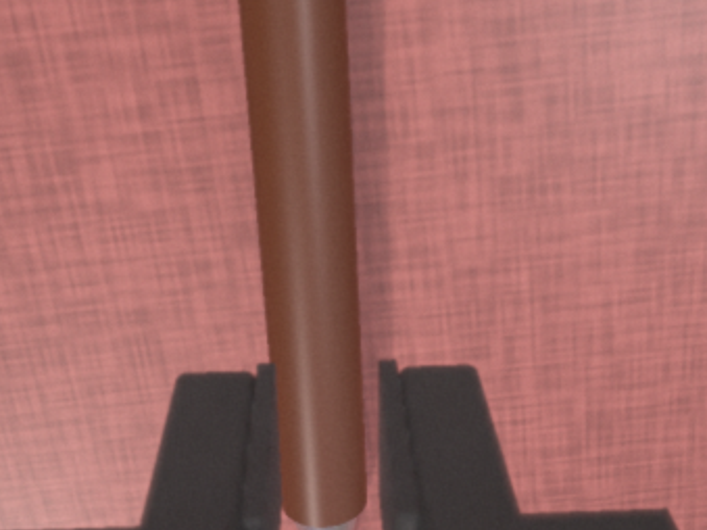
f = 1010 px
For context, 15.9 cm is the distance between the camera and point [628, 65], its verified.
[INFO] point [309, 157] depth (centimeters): 14.7
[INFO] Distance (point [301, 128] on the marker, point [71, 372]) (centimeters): 6.6
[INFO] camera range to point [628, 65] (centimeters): 15.9
